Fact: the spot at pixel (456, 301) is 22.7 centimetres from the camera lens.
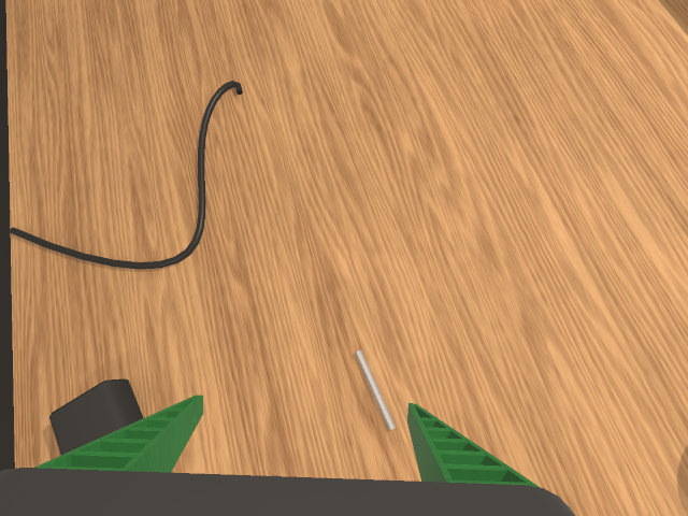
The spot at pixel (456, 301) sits 22.7 centimetres from the camera.
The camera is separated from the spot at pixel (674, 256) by 22.5 centimetres.
